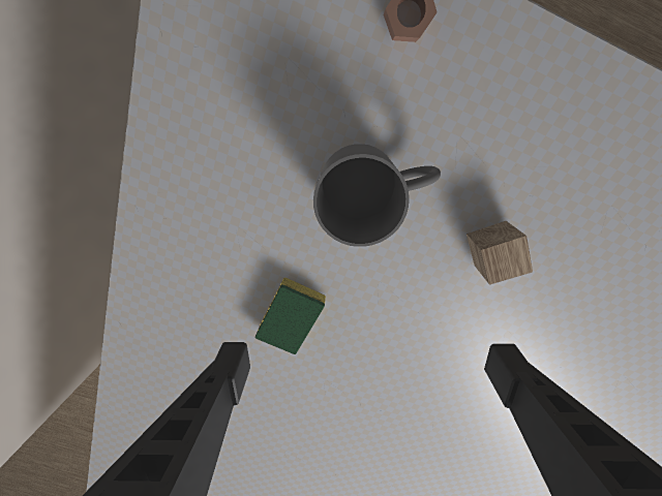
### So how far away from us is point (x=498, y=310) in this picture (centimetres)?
41.4

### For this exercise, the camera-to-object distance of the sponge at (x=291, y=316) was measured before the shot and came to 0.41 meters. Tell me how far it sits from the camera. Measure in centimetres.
41

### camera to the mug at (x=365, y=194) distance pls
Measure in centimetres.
35.8

